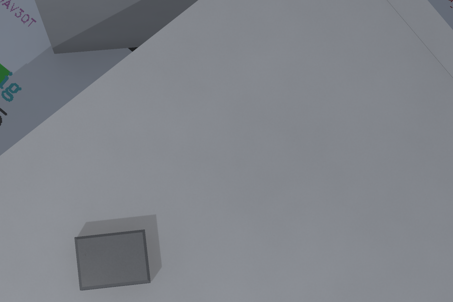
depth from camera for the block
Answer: Approx. 0.49 m
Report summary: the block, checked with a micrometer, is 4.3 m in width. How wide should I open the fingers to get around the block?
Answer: About 0.033 m, going by the photo. Is 4.3 m a typo?
